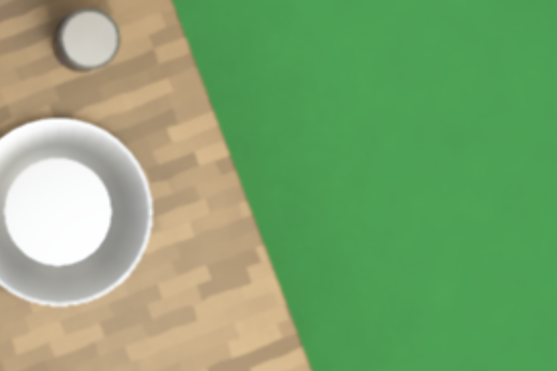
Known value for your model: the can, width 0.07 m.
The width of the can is 0.07 m.
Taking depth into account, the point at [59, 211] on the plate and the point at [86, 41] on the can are 0.21 m apart.
